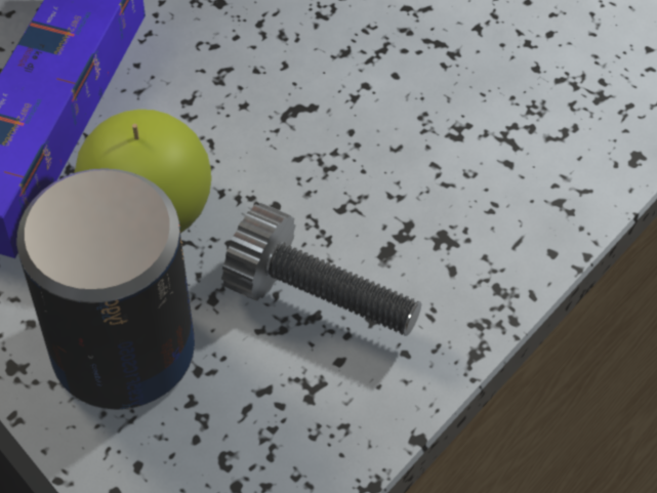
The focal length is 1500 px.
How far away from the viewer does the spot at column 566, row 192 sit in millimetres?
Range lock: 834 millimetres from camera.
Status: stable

834

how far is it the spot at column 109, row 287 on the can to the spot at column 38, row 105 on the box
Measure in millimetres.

187

